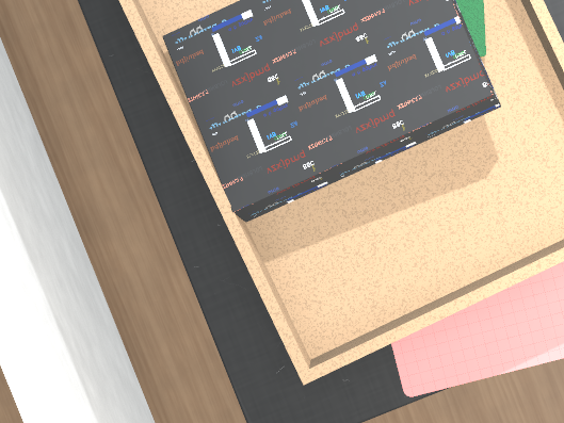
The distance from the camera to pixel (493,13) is 3.1m.
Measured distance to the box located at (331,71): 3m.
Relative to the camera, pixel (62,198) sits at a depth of 4m.
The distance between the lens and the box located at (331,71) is 3m.
